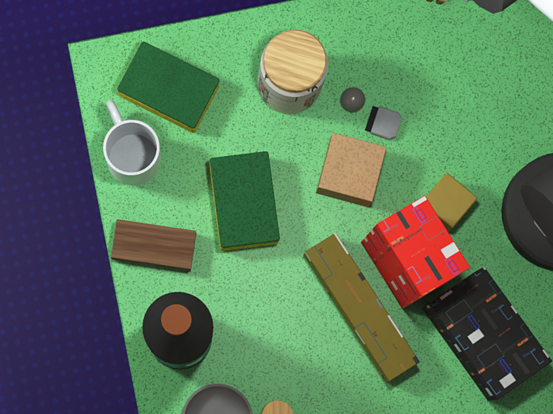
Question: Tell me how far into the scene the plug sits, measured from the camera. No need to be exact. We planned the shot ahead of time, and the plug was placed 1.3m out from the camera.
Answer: 1.3m.

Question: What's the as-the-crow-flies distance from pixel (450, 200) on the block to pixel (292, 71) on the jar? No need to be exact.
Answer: Around 0.2m.

